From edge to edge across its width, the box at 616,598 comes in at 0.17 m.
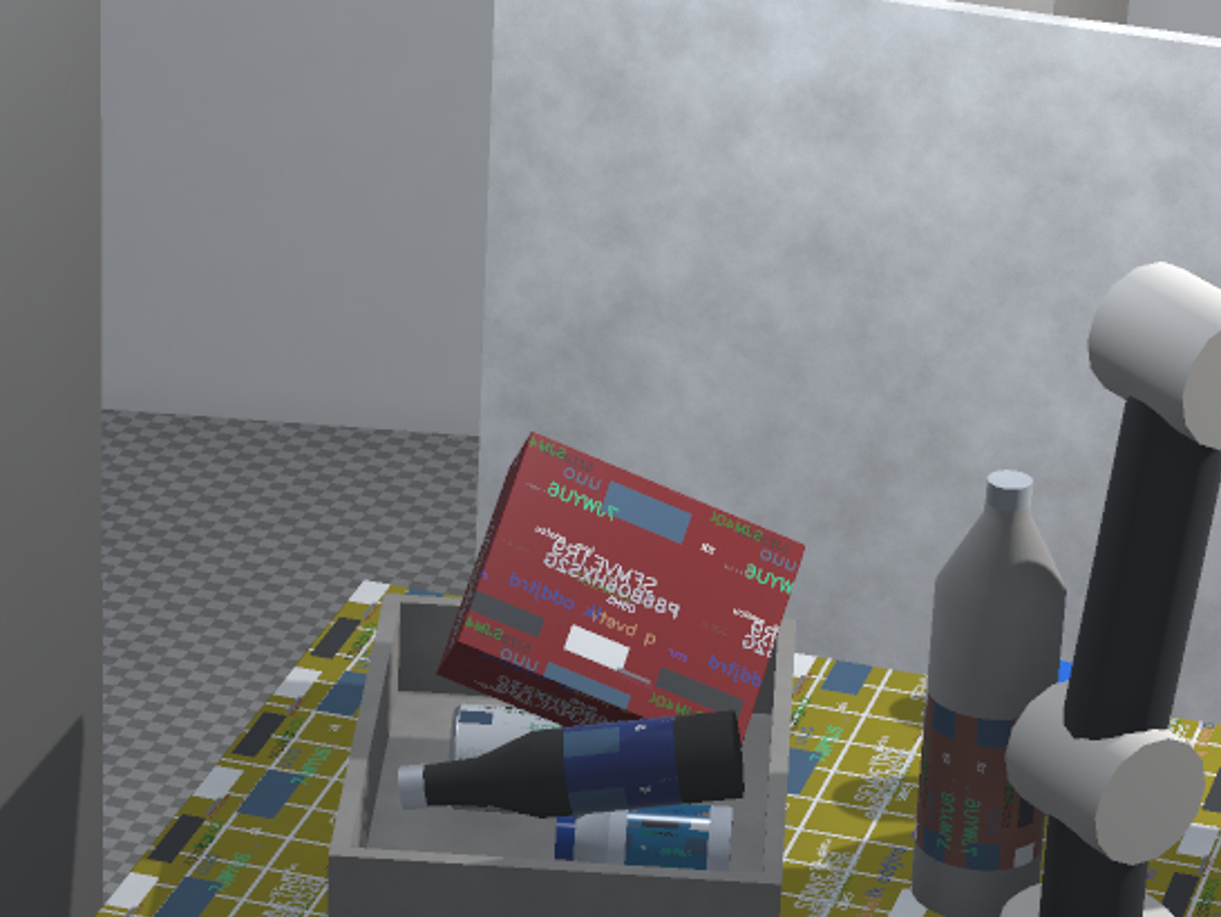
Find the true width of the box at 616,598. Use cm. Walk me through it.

Actual span ≈ 17.0 cm (given)
Answer: 17.0 cm
